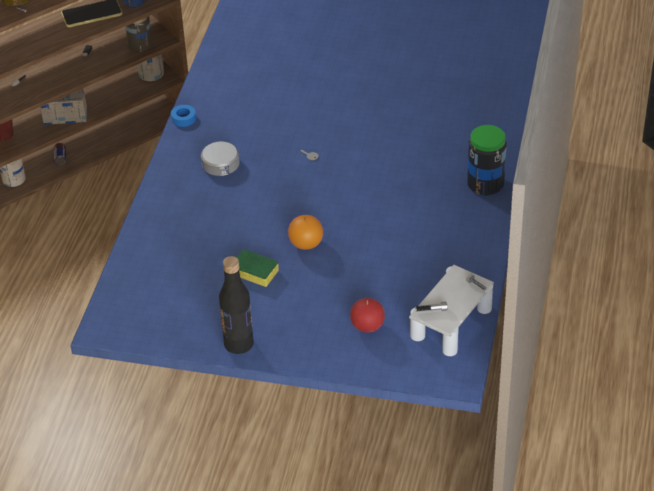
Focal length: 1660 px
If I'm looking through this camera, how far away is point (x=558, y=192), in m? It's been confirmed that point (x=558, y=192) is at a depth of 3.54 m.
3.54 m
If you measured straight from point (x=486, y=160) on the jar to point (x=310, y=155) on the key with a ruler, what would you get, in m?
around 0.35 m
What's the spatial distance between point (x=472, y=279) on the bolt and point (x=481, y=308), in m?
around 0.06 m
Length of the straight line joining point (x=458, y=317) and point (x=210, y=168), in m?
around 0.6 m
